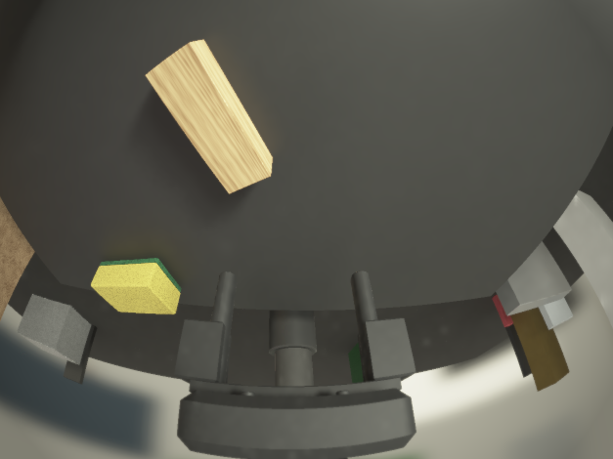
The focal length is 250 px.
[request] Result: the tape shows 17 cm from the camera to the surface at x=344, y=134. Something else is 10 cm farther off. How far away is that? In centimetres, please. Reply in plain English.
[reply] That comes to 27 cm.
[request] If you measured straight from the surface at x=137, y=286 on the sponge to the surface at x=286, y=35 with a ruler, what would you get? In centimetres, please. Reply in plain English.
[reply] Straight line: 27 cm.
